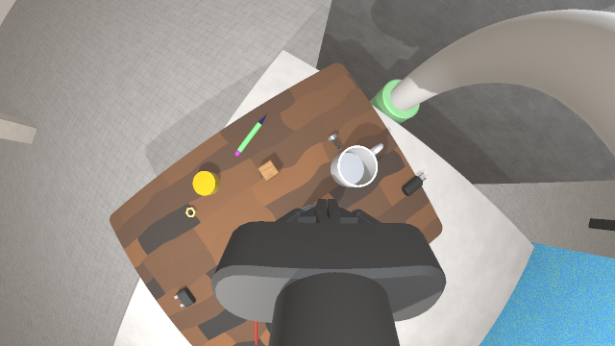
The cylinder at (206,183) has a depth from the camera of 443 mm.
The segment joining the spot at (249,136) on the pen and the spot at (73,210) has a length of 1449 mm.
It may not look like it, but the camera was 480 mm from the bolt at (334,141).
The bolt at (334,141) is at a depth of 480 mm.
